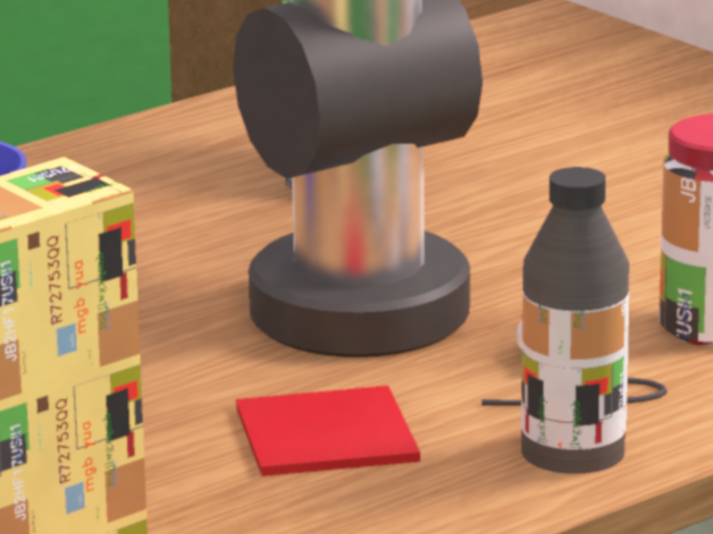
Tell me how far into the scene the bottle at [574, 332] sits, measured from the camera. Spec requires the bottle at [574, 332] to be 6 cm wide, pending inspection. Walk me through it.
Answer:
Actual span ≈ 5.5 cm
Opposite edges: (523, 319), (628, 321)
Apparent span = √((628 − 523)² + (321 − 319)²) = 105 px
Focal length ≈ 3310 px
Depth = focal length × actual span / apparent span = 3310 × 5.5 / 105 = 173.4 cm
